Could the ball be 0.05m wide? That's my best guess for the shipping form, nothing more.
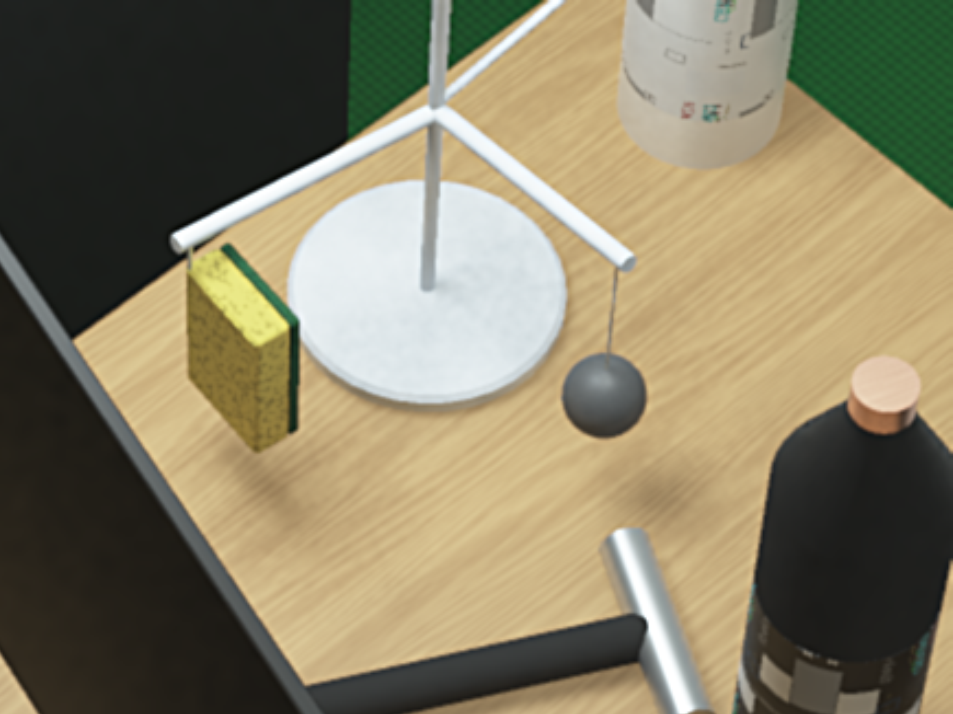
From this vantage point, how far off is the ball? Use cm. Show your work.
Actual size ≈ 4.2 cm
Edges: (561, 395), (647, 395)
Apparent size = 647 - 561 = 86 px
Focal length ≈ 4830 px
Distance from the camera = focal length · actual size / apparent size = 4830 · 4.2 / 86 = 235.9 cm
